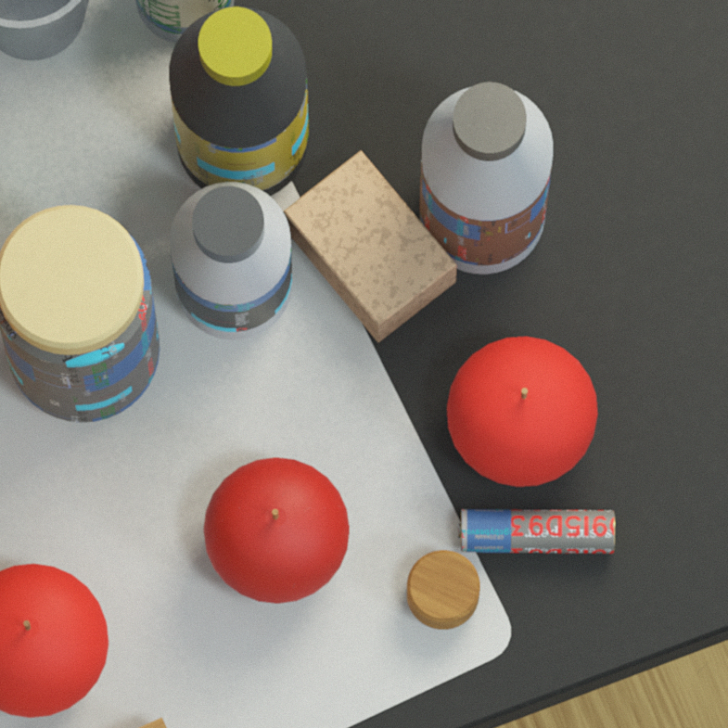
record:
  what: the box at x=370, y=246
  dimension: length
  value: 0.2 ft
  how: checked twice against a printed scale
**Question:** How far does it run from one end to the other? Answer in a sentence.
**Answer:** The true length of the box at x=370, y=246, not its pixel size, is 0.2 ft.

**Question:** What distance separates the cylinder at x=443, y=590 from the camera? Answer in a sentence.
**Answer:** Along the camera's viewing axis, the cylinder at x=443, y=590 is 7 ft out.

